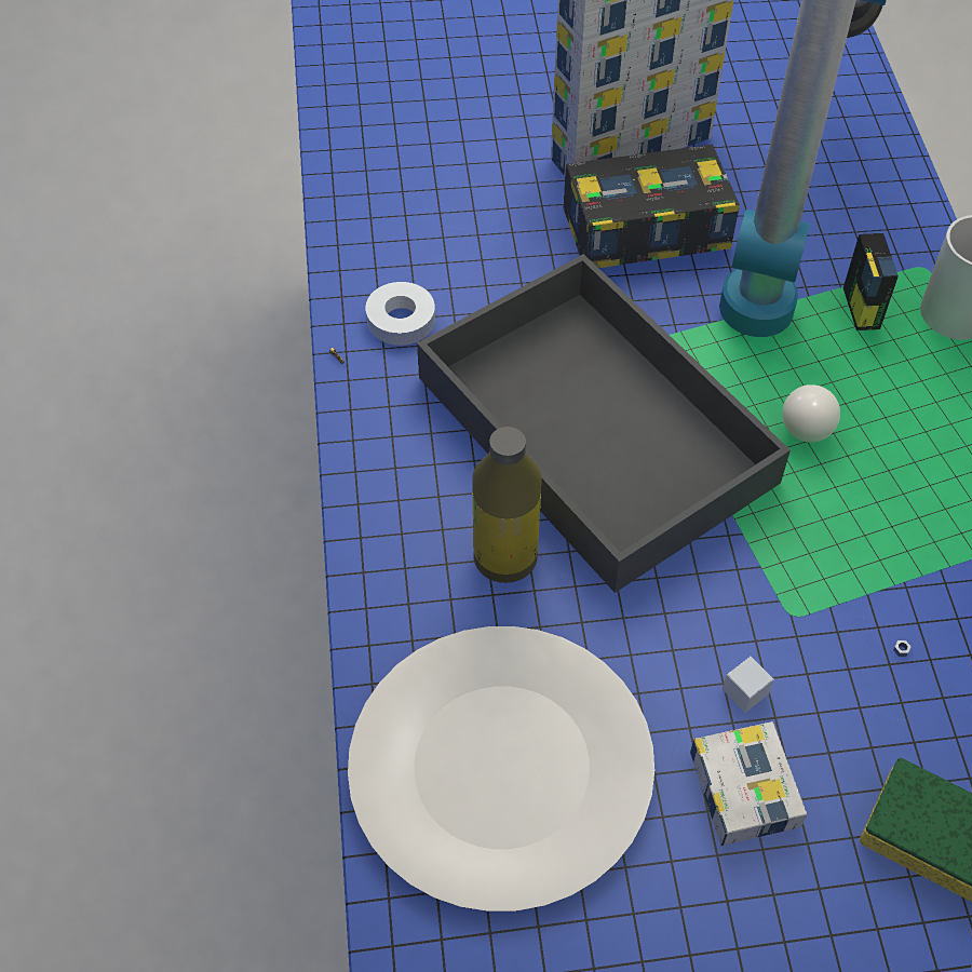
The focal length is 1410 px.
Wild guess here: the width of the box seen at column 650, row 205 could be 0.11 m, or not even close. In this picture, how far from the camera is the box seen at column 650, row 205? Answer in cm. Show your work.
Physical span: about 11.6 cm
Edges: (644, 153), (658, 258)
Span in pixels = sqrt((658 - 644)^2 + (258 - 153)^2) = 106 px
Depth = focal length * physical span / span in pixels = 1410 * 11.6 / 106 = 154.3 cm
